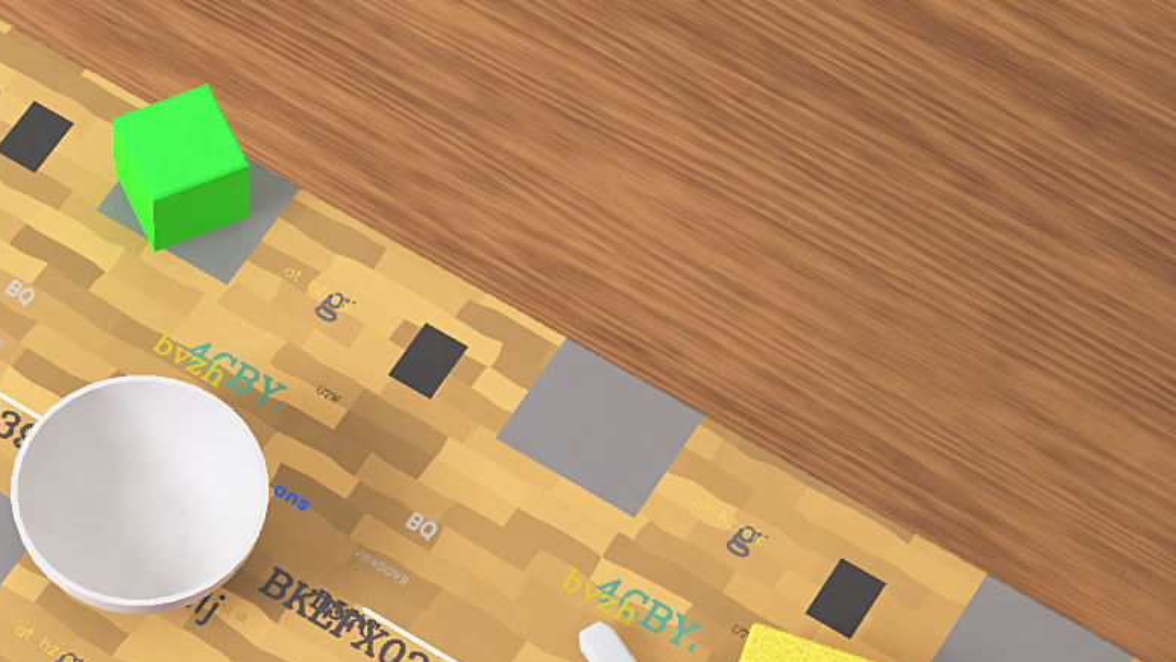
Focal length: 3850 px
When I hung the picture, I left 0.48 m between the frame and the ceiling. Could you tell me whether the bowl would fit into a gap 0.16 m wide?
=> Yep.
